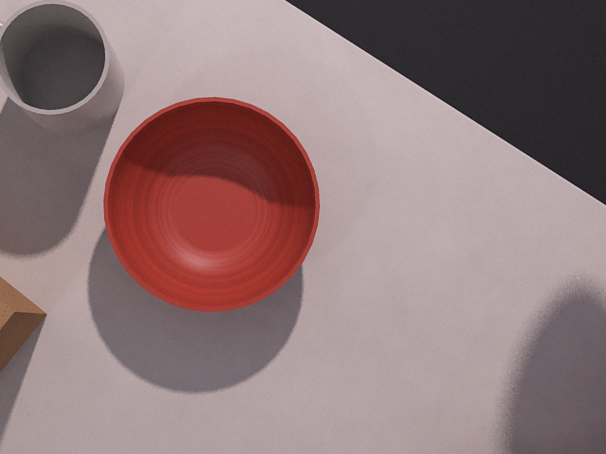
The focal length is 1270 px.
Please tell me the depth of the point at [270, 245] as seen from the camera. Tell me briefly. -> 36 inches from the camera.
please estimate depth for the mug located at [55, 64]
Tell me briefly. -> 37 inches or so.
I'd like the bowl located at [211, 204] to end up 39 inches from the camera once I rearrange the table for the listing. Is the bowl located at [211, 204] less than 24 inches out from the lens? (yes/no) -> No
